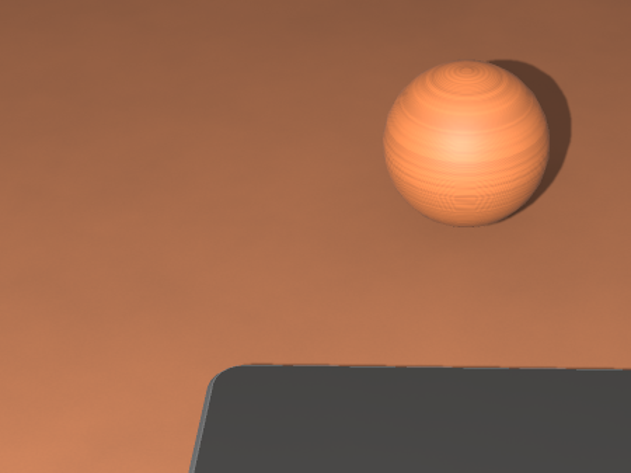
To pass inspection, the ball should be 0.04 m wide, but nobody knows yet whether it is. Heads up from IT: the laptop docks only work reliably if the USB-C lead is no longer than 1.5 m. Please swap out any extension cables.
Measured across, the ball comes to 0.05 m.
